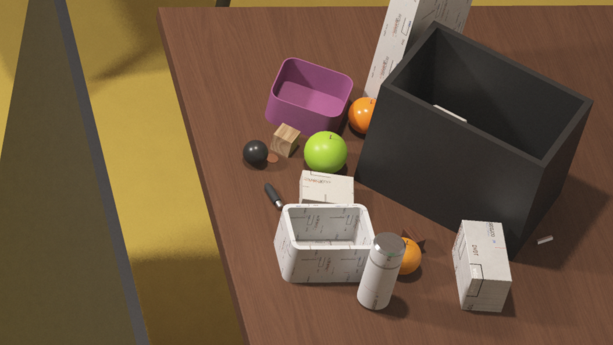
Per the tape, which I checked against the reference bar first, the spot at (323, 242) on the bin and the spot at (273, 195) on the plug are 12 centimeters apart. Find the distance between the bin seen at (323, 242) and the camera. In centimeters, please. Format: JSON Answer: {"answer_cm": 510}
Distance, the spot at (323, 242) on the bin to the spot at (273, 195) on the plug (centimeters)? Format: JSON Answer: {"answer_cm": 12}
